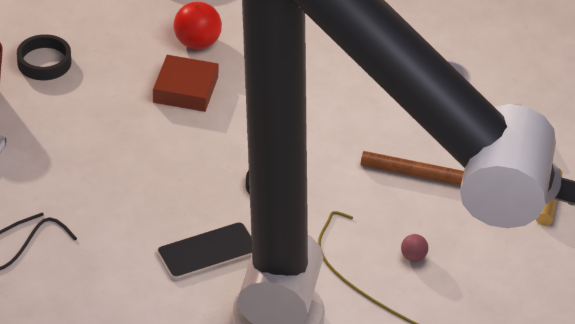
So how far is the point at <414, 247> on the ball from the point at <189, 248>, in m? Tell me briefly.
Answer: Looks like 0.35m.
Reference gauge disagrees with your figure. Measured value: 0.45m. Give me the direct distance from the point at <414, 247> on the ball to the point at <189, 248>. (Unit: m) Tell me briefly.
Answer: Straight line: 0.45m.
